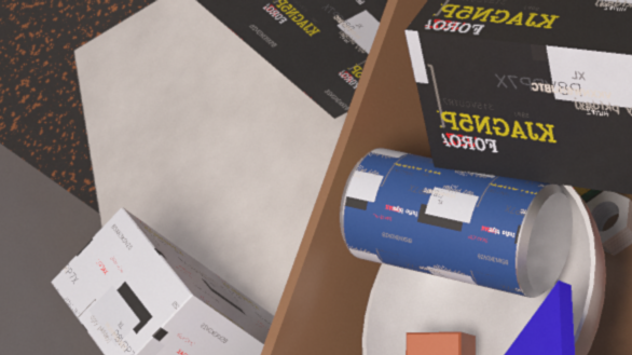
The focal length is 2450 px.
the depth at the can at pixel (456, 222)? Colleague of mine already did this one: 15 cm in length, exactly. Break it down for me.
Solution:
Actual span = 15.0 cm (as stated)
Edge pixels: (342, 199), (568, 246)
Span in the image = √((568 - 342)² + (246 - 199)²) = 231 px
Depth = focal length × actual span / span in the image = 2450 × 15.0 / 231 = 159.1 cm
